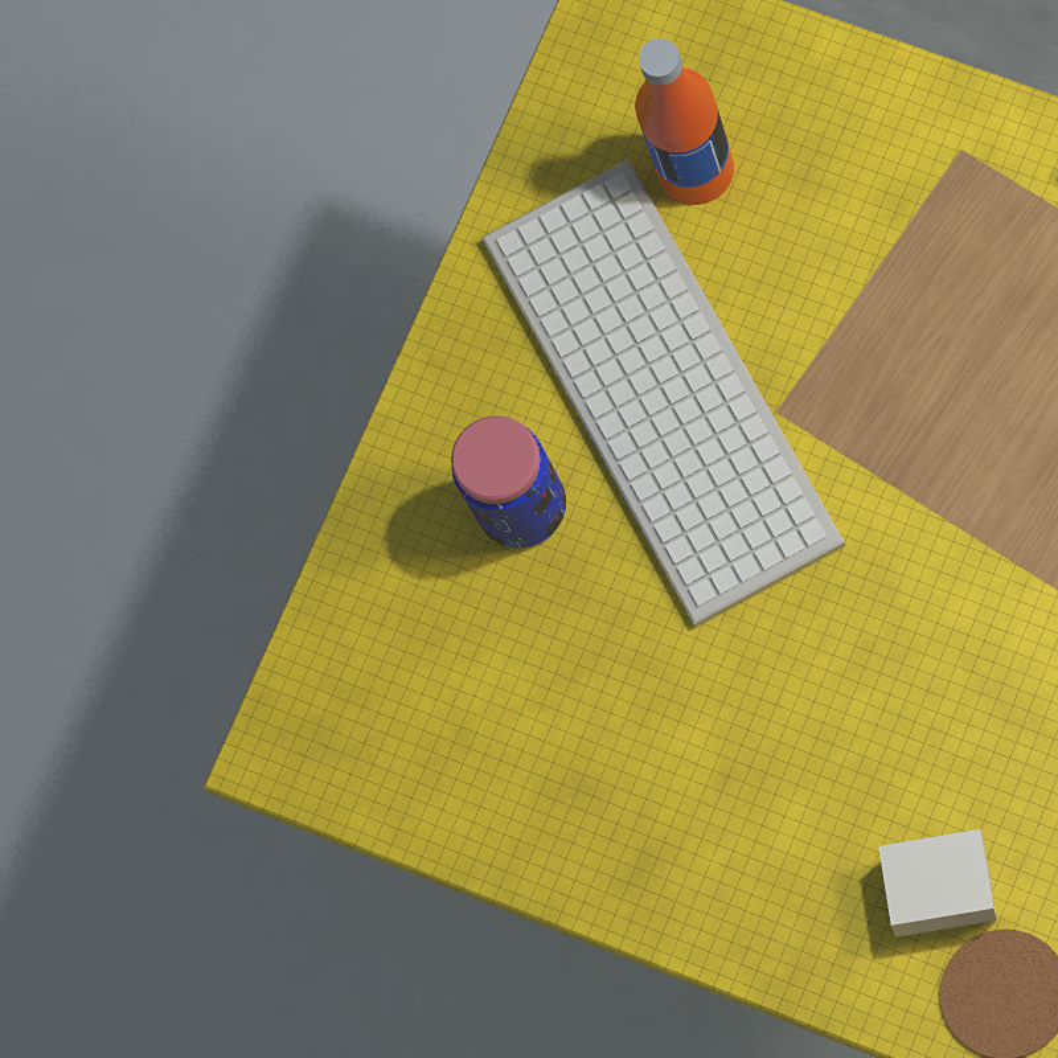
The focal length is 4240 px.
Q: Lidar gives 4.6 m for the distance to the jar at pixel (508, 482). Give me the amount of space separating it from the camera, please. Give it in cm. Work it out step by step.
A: Depth ≈ 460.0 cm (given)
There's nothing to calculate: the depth is 460.0 cm.
